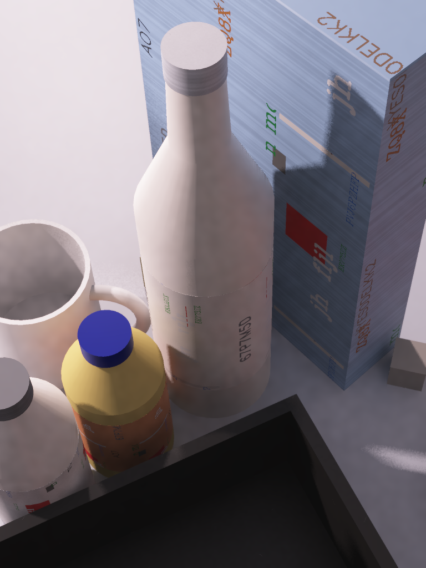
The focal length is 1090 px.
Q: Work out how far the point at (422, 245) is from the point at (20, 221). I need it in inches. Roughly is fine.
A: About 11 inches apart.
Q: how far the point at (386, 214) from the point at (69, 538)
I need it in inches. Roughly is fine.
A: About 10 inches, straight-line.
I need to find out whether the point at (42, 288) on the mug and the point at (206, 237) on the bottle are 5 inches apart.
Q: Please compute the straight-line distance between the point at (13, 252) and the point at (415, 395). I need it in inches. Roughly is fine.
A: 11 inches
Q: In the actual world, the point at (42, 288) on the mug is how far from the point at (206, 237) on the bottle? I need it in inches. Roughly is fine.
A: Estimated: 10 inches.
